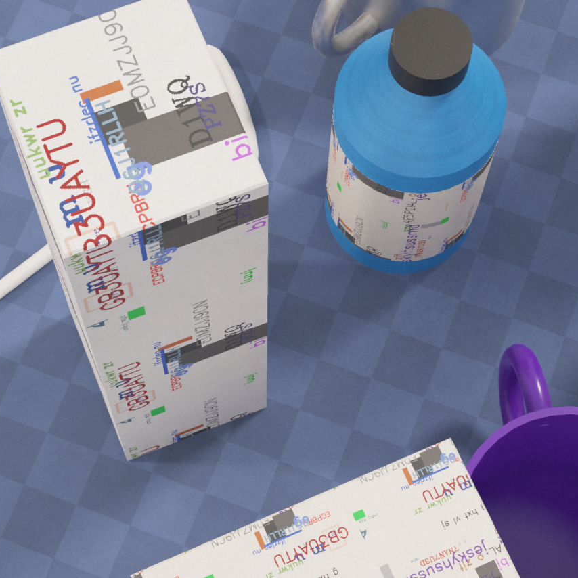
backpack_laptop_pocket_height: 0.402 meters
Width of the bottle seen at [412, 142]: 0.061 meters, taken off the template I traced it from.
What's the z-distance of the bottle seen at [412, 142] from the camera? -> 0.545 meters from the camera.
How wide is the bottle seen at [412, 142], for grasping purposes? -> 0.061 meters wide.
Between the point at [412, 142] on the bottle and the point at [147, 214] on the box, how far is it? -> 0.156 meters
